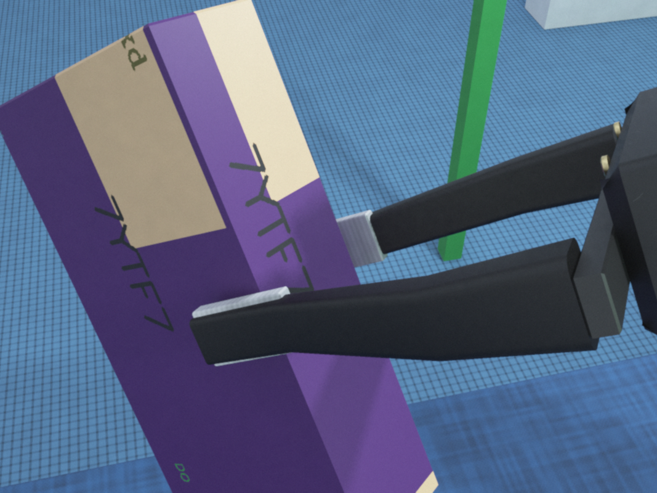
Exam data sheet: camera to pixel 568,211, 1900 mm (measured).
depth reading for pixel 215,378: 243 mm.
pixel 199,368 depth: 246 mm.
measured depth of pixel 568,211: 1900 mm.
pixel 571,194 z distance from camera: 244 mm.
